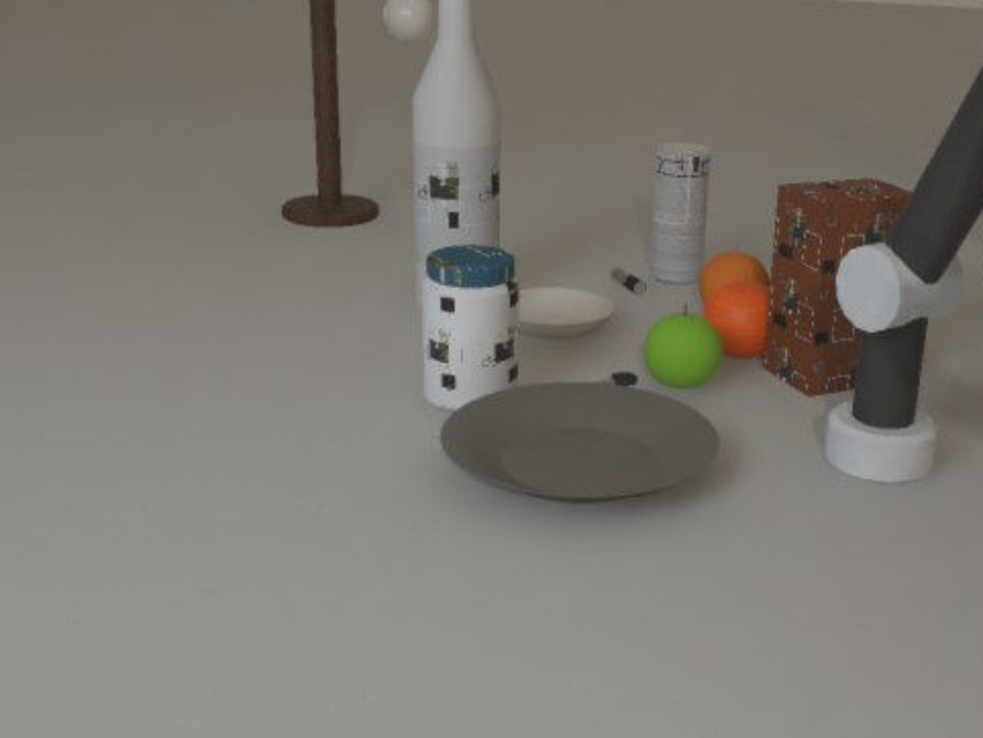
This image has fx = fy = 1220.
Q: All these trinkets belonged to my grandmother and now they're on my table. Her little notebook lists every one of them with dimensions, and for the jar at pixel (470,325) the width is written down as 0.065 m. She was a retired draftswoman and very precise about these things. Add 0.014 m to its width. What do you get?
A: It works out to 0.079 m.
